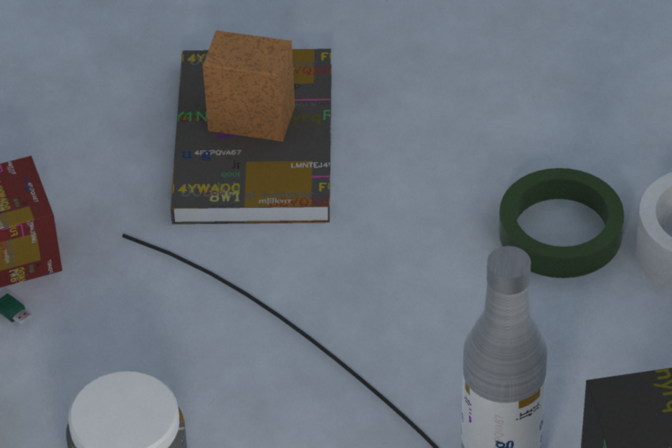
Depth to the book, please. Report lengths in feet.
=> about 6.8 ft
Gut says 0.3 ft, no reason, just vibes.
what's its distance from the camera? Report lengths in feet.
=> about 6.8 ft
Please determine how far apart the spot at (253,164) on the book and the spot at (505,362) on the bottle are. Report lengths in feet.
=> about 1.3 ft
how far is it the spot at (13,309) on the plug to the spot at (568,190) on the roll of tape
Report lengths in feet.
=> about 1.5 ft
